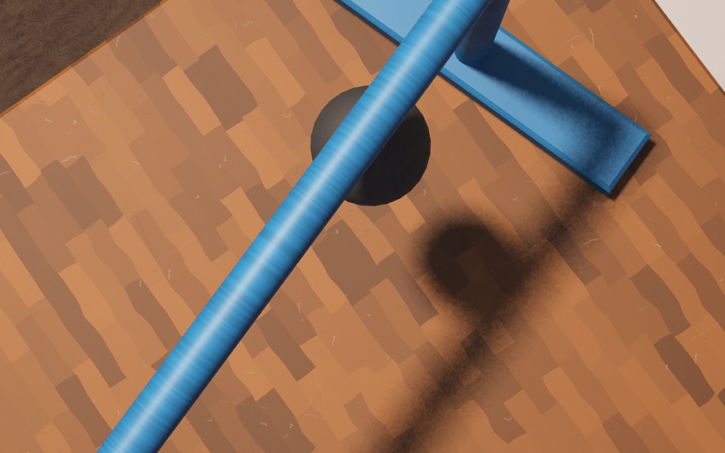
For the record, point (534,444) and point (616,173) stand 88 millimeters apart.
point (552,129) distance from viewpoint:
442 millimeters.
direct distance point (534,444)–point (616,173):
88 millimeters.
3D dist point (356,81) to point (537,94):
58 millimeters.
